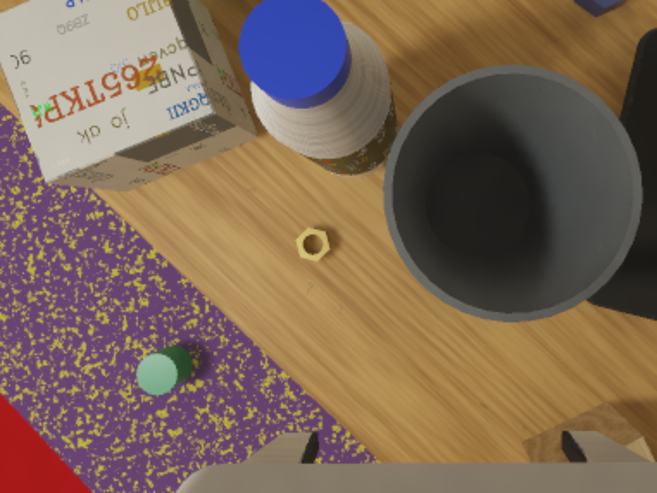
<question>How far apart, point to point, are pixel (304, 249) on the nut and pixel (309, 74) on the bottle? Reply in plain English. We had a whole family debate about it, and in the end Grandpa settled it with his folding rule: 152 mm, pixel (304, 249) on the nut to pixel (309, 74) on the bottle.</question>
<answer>Using the given value, 152 mm.</answer>
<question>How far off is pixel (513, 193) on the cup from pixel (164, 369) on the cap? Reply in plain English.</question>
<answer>I get 199 mm.</answer>
